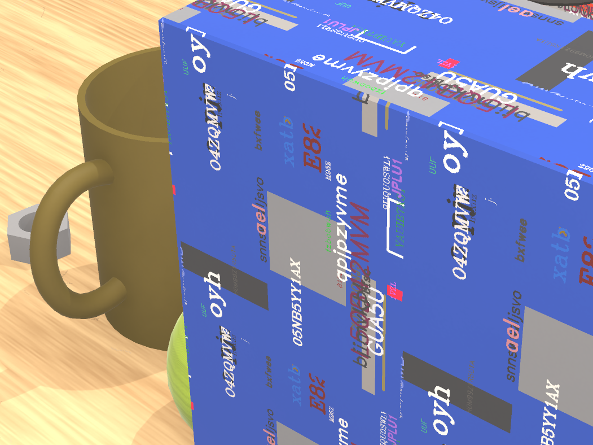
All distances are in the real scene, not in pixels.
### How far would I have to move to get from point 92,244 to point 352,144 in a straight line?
Around 328 millimeters.

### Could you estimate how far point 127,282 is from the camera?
I'd estimate 551 millimeters.

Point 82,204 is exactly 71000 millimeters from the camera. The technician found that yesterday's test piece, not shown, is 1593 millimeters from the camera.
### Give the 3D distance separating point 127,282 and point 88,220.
Straight line: 97 millimeters.

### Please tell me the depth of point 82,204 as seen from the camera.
I think there's been a mix-up: it looks like 653 millimeters, not 71000 millimeters.

